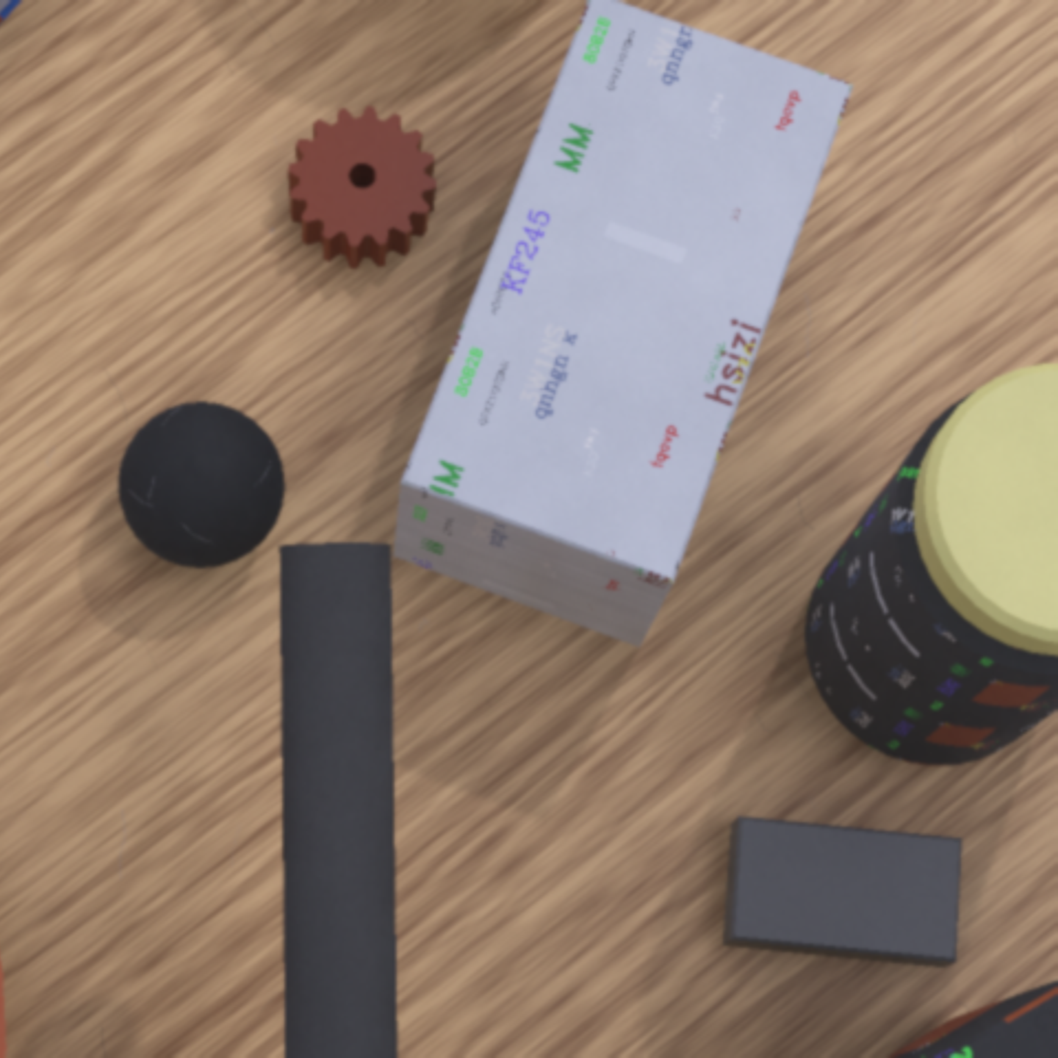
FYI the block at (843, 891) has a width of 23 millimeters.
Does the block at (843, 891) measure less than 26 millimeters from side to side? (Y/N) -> Y
